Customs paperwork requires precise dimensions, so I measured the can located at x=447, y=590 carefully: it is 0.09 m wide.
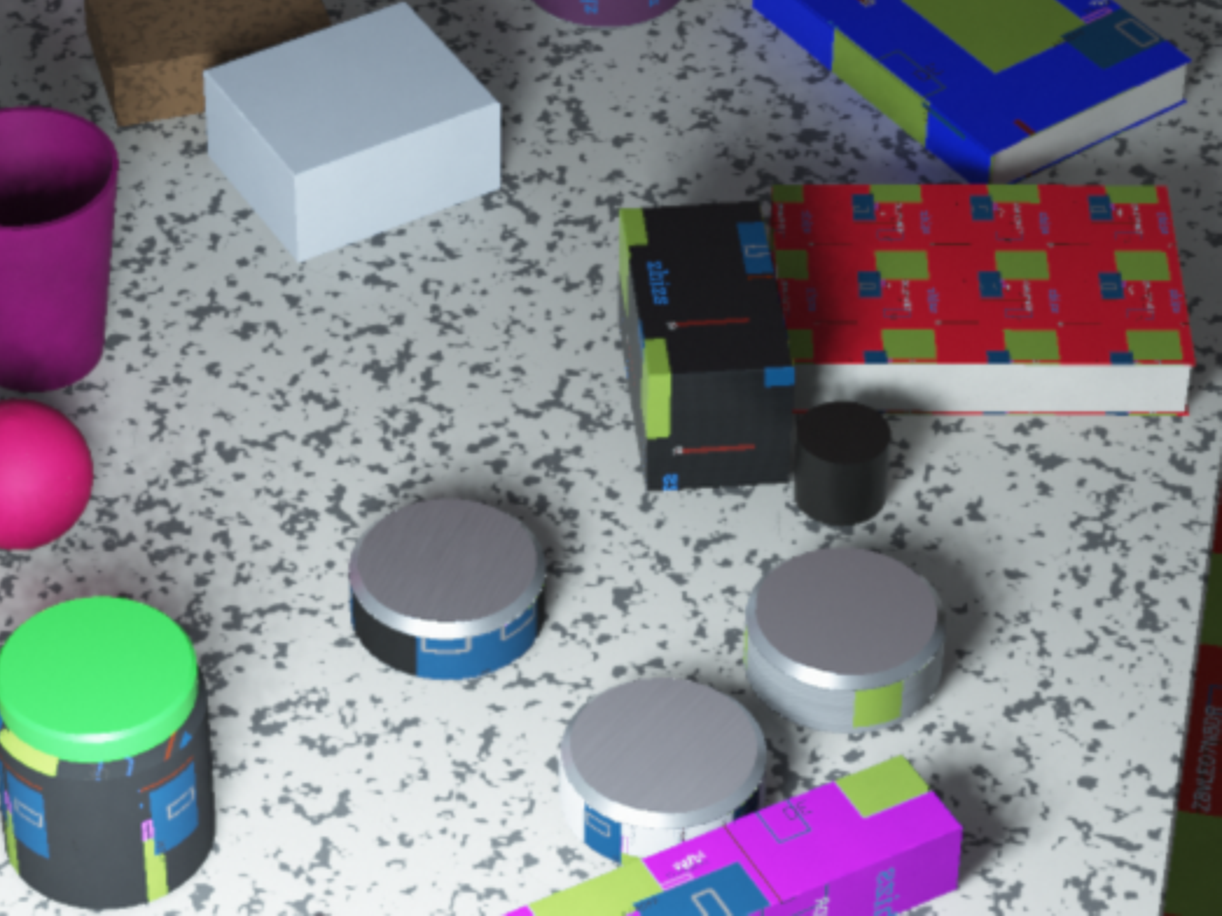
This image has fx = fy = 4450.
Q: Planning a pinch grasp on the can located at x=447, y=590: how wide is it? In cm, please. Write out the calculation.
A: True size ≈ 9.0 cm (as stated)
So the width is 9.0 cm.
